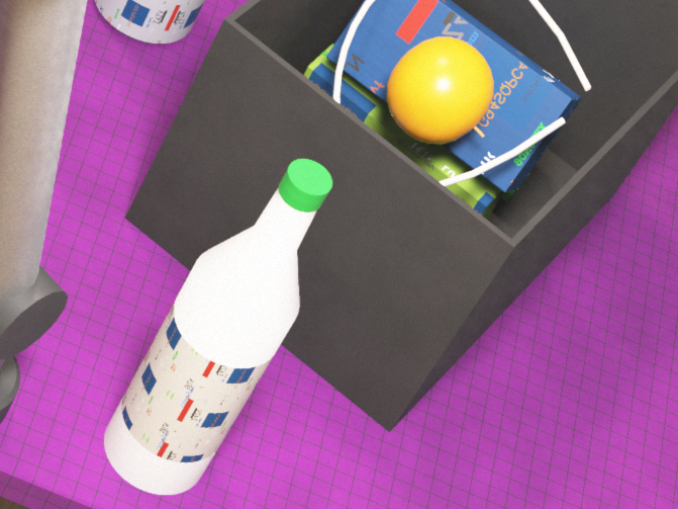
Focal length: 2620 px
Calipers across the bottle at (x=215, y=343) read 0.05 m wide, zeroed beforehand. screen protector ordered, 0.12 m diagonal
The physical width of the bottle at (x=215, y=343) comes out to 0.05 m.
